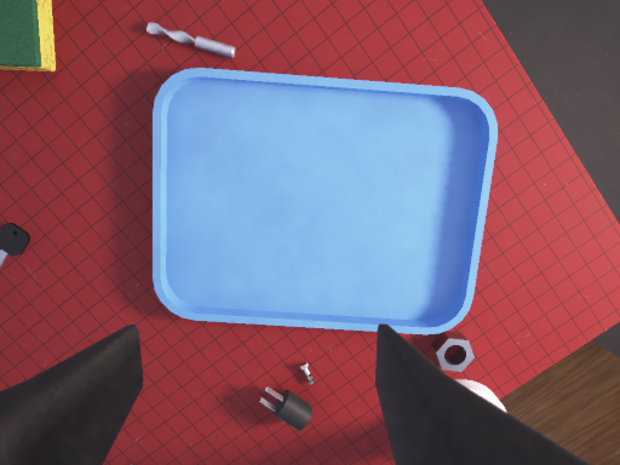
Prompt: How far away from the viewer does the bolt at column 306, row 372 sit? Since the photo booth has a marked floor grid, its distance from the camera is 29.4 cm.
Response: 29.4 cm

